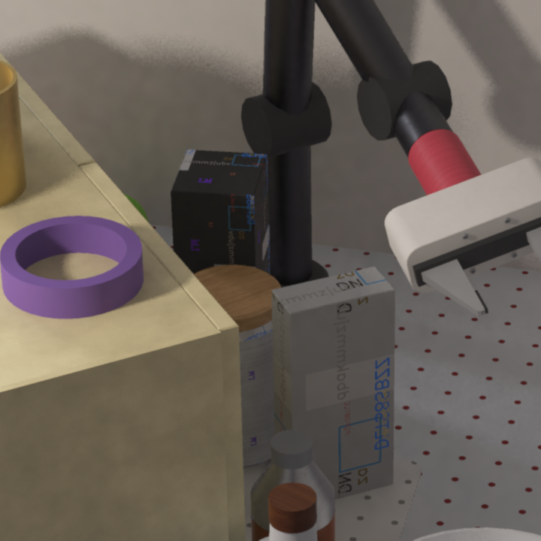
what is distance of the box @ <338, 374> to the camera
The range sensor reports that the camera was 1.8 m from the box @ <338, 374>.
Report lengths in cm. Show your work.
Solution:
Distance from the camera = 180.0 cm, as given
So the depth is 180.0 cm.
